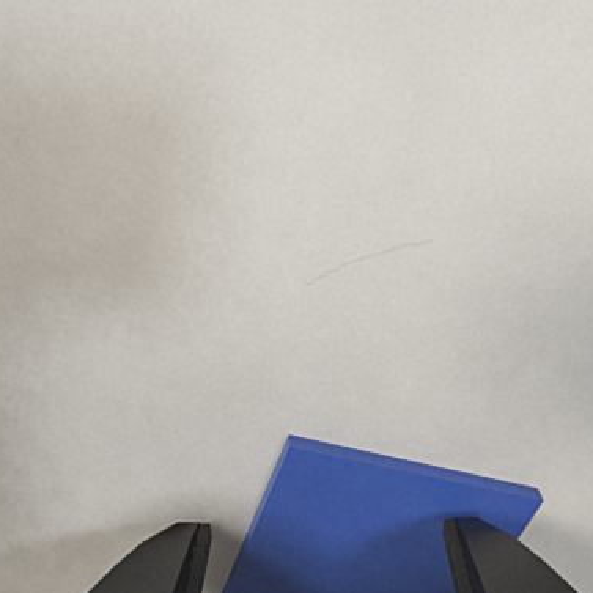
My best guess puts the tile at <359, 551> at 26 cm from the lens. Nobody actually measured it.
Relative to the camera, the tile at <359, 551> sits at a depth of 14 cm.
